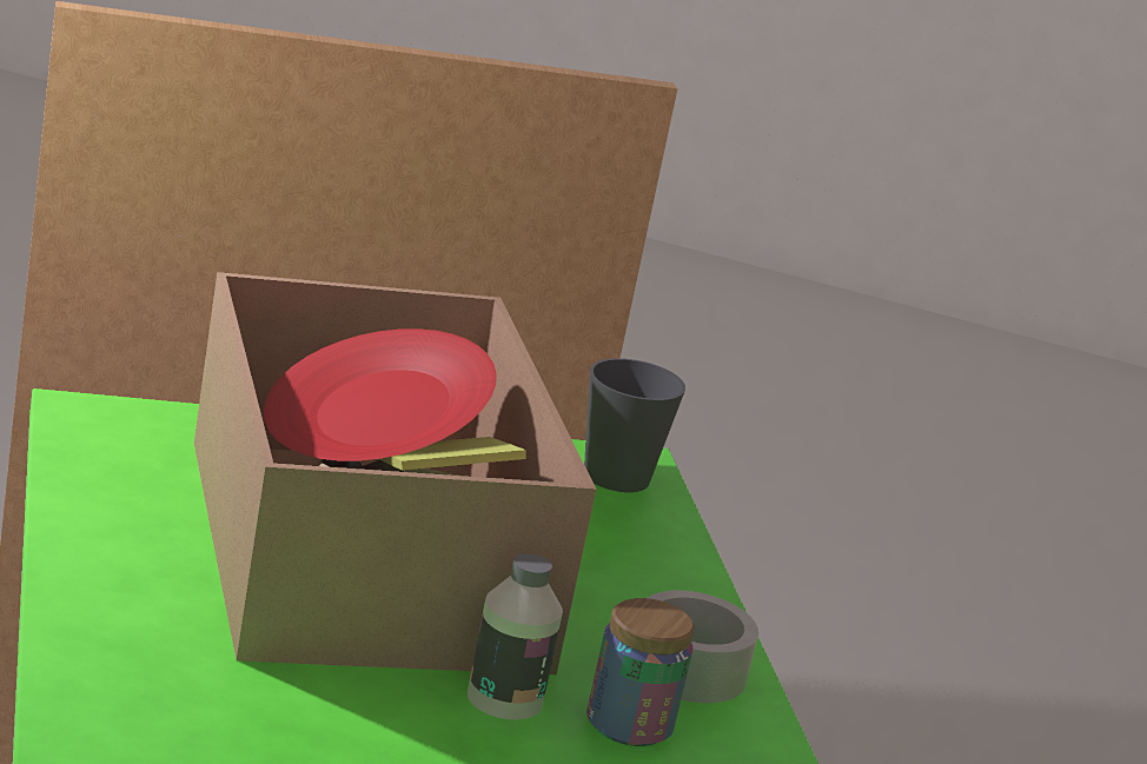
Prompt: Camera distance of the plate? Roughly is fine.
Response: About 208 cm

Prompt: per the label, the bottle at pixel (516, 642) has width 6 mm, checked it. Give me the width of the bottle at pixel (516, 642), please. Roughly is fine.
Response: It looks closer to 6 cm, so I'd double-check that 6 mm.

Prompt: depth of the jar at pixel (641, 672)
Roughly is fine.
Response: About 185 cm

